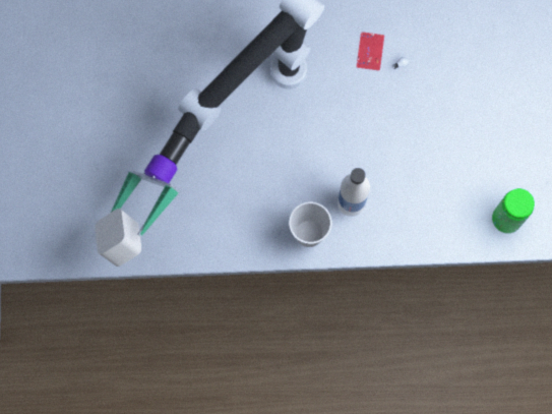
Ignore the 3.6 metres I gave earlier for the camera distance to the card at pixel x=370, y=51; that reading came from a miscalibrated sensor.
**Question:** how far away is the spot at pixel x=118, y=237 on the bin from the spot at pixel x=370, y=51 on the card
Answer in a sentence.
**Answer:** That's roughly 0.71 metres.

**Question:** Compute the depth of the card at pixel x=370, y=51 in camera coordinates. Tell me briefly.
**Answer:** About 2.71 metres.

